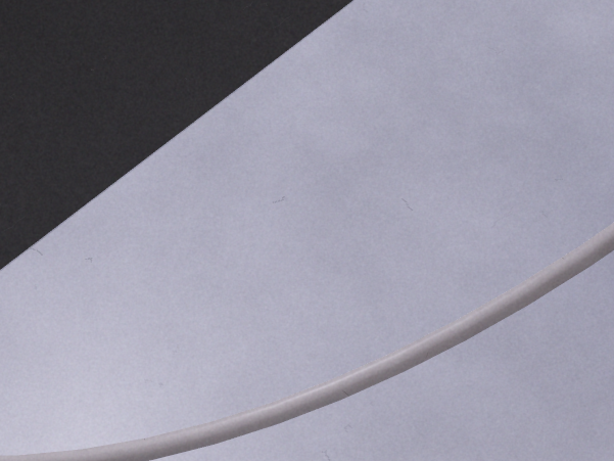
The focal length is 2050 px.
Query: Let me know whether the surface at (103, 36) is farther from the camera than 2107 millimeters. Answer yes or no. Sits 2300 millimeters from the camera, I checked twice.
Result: yes
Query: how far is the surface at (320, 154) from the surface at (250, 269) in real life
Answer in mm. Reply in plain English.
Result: It comes to 73 millimeters.
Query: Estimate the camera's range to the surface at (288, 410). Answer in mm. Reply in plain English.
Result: The camera is 655 millimeters from the surface at (288, 410).
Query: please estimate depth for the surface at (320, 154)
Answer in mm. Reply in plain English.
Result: The depth is 978 millimeters.
